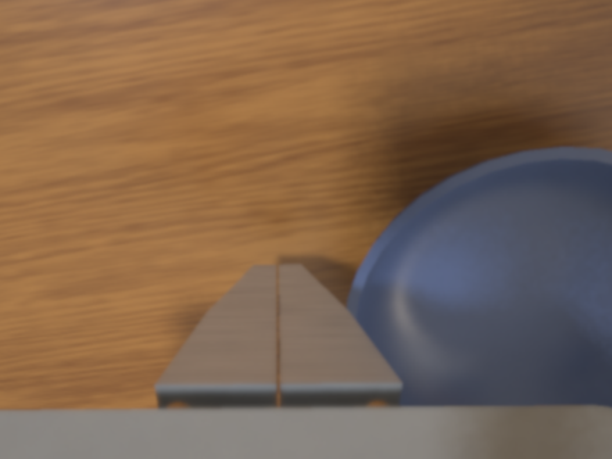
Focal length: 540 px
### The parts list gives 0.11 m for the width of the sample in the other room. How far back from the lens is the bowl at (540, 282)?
around 0.173 m

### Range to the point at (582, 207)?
around 0.159 m

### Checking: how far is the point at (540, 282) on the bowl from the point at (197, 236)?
around 0.107 m

